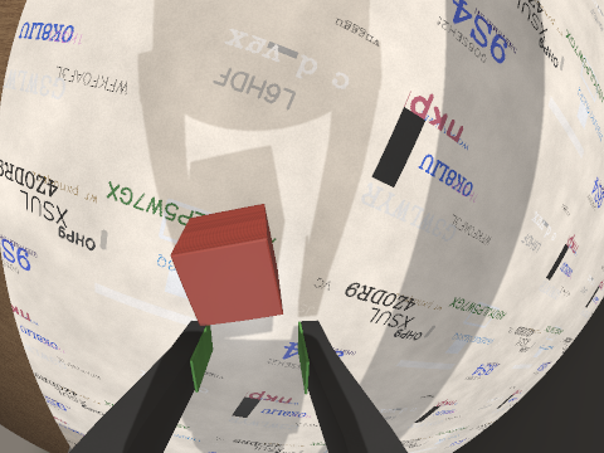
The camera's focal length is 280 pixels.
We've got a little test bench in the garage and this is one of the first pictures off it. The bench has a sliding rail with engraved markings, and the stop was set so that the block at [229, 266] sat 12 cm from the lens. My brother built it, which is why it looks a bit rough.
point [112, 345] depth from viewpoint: 19 cm
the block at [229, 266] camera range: 12 cm
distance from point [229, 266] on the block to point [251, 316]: 3 cm
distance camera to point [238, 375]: 22 cm
